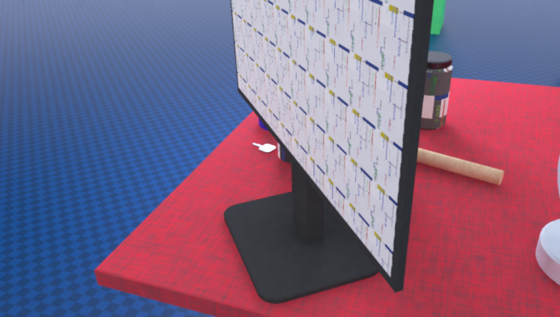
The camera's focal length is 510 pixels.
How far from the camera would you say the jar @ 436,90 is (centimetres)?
97.7
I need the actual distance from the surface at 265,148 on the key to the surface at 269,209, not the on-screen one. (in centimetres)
21.3
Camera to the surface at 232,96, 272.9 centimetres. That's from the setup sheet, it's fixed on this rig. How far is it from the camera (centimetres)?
272.9
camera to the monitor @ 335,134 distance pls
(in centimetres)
49.7
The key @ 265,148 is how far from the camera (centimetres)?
95.2
